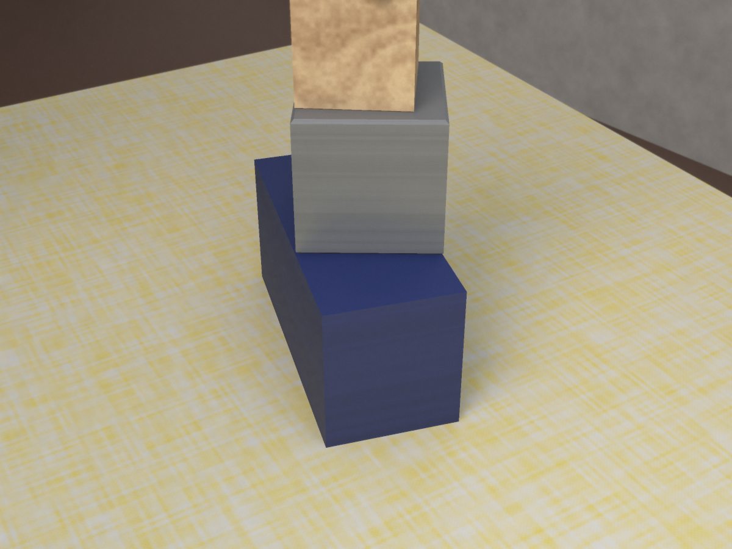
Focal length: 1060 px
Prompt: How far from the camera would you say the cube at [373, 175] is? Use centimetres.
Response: 32.9

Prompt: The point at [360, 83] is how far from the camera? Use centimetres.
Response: 31.9

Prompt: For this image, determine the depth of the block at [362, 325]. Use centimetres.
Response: 32.4

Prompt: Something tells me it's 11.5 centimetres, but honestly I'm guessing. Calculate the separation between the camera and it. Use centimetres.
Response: 32.4

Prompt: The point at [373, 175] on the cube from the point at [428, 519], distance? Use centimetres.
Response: 10.7

